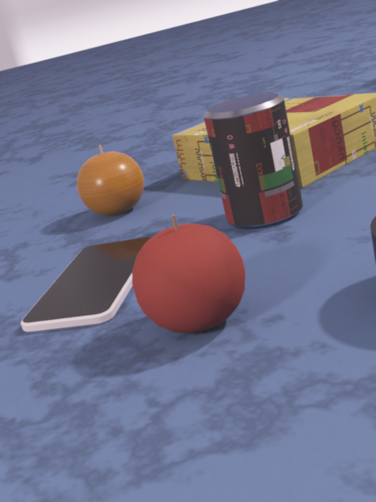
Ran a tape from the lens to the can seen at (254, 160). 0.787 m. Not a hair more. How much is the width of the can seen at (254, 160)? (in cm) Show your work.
Distance from the camera = 78.7 cm (from the question)
Edges: (215, 169), (293, 154)
Apparent span = sqrt((293 - 215)^2 + (169 - 154)^2) = 79 px
Focal length: about 680 px
Physical span = distance from the camera * apparent span / focal length = 78.7 * 79 / 680 = 9.1 cm
